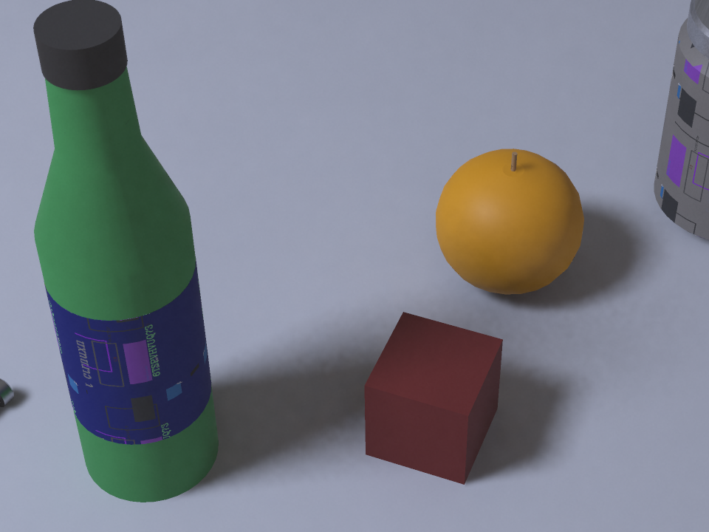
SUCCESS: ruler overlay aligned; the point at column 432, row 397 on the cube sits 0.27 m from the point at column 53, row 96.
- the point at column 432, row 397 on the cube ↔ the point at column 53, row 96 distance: 0.27 m.
